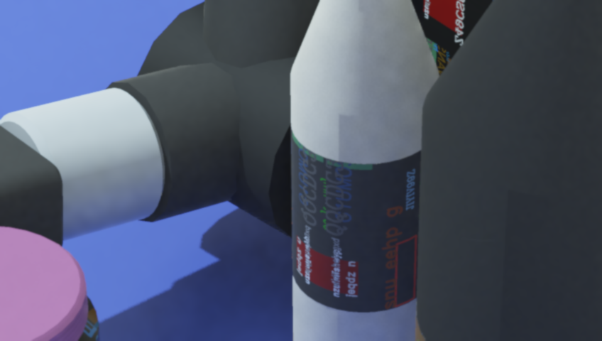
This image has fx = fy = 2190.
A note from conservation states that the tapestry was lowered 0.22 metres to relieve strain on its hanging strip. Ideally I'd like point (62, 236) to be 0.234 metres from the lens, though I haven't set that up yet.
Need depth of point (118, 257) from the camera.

1.015 metres

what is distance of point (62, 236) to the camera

0.892 metres

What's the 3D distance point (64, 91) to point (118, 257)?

0.149 metres

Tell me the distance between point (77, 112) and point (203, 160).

0.058 metres

